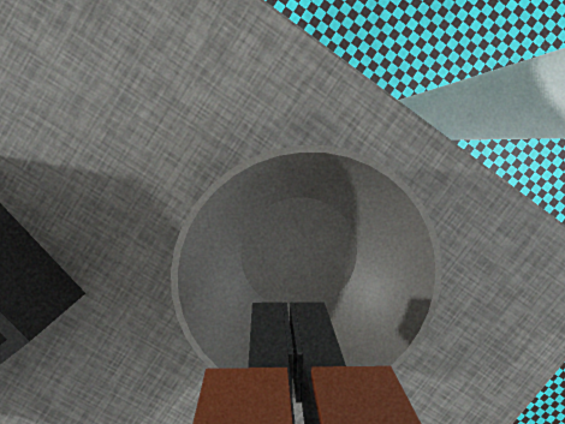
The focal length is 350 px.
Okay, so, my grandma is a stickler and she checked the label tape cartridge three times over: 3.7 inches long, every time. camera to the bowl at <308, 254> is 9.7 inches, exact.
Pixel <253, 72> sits 8.9 inches from the camera.
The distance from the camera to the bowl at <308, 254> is 9.7 inches.
